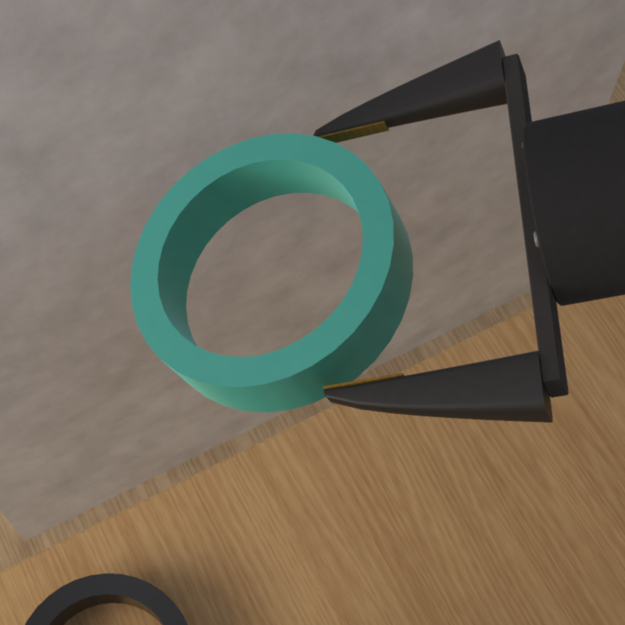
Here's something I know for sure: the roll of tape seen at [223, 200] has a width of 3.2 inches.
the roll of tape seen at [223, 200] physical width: 3.2 inches.
